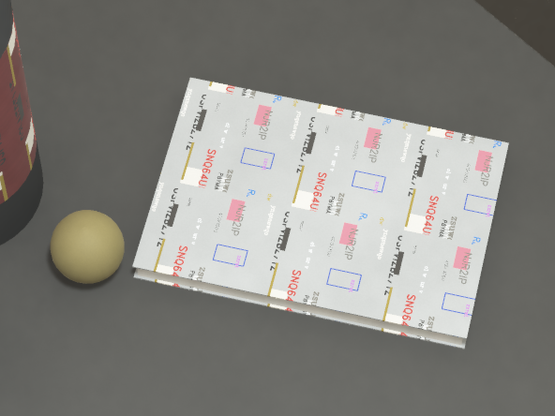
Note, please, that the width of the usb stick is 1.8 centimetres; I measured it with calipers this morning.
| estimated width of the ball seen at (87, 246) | 3.9 centimetres |
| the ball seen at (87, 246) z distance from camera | 103.8 centimetres |
